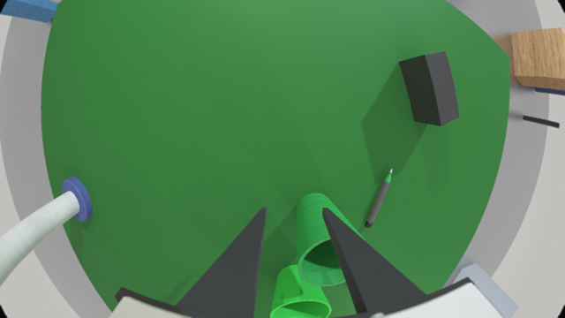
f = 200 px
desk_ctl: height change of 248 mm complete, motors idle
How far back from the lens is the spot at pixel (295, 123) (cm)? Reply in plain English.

Roughly 22.6 cm.

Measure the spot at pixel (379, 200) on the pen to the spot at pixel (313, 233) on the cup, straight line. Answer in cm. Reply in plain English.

Straight line: 13.9 cm.

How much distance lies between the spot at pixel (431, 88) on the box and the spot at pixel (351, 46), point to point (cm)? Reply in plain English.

Just about 10.8 cm.

